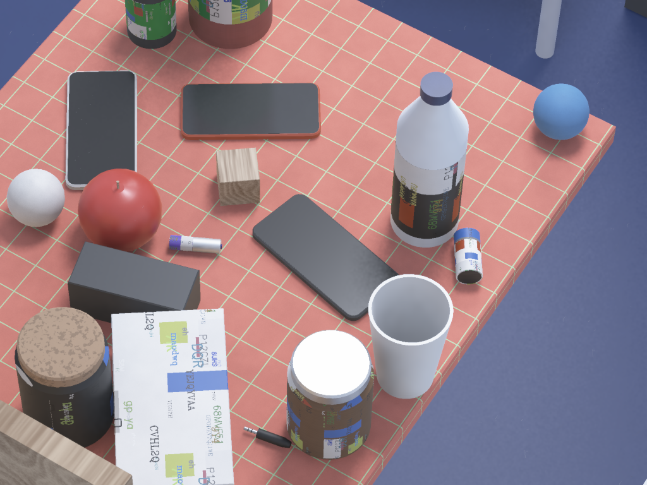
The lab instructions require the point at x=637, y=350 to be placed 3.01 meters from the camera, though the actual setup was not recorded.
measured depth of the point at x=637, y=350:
3.44 meters.
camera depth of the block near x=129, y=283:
2.36 meters.
